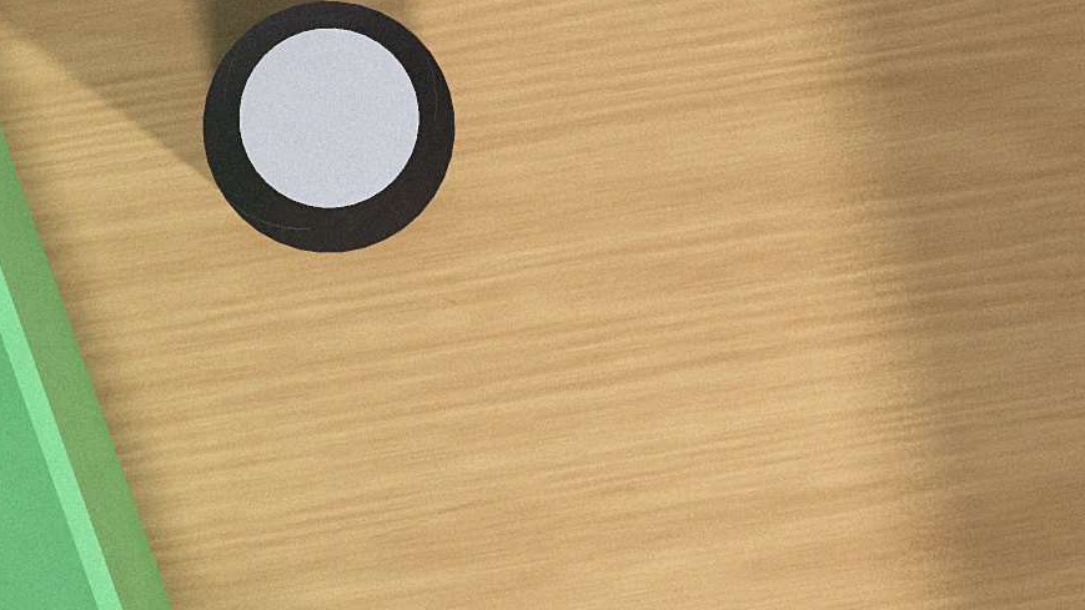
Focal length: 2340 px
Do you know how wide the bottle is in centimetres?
Approximately 4.5 cm.
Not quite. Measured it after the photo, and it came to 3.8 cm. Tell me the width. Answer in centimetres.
3.8 cm.
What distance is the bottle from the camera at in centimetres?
Approximately 32.6 cm.
